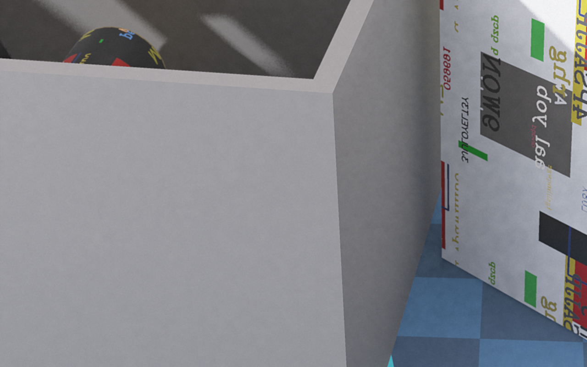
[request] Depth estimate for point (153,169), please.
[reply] 54.1 centimeters
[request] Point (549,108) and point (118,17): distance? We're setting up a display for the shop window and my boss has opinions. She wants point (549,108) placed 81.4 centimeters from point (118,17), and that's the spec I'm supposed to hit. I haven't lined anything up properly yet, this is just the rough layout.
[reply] 31.1 centimeters
